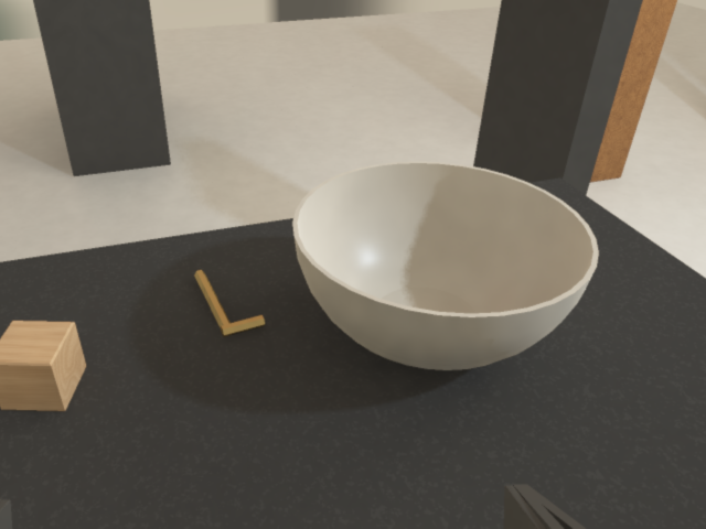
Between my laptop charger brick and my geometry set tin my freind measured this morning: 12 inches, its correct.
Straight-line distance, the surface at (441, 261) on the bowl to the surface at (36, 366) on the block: 12 inches.
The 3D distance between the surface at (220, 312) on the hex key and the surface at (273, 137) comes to 92 inches.
